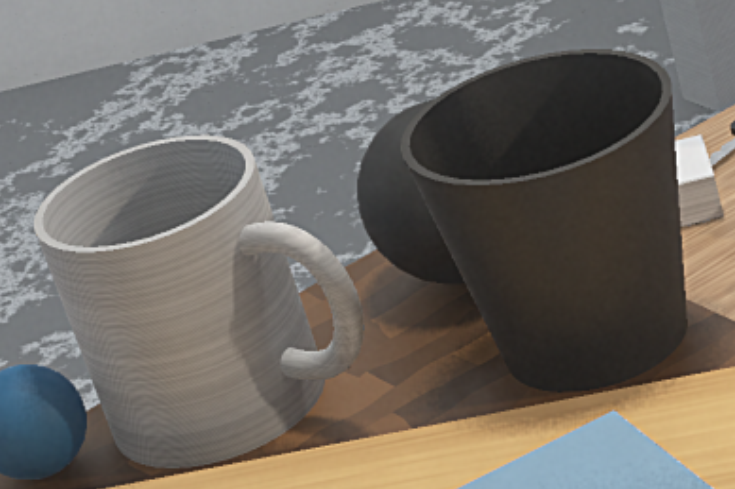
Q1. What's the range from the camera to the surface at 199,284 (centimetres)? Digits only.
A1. 90.1

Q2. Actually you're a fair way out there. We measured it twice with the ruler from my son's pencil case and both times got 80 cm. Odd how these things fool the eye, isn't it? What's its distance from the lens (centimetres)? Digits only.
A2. 80

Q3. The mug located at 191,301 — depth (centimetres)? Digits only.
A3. 80.1

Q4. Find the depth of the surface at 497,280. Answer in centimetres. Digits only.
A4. 78.6

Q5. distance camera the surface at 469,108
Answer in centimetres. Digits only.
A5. 82.4

